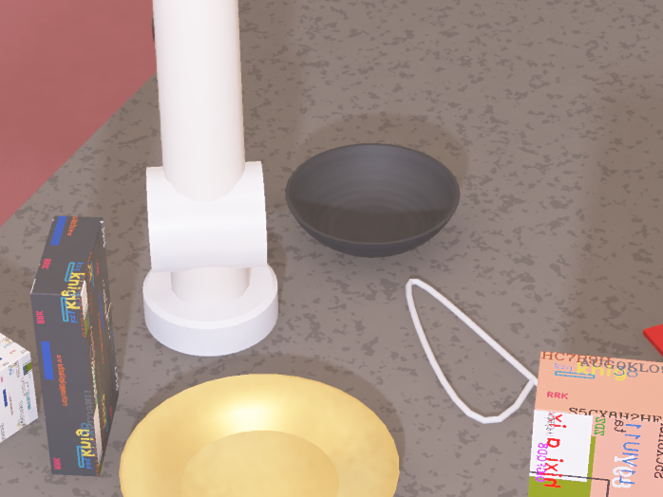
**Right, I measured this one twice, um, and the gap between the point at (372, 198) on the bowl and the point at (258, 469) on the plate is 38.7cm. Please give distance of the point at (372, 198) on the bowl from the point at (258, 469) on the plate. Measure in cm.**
38.7

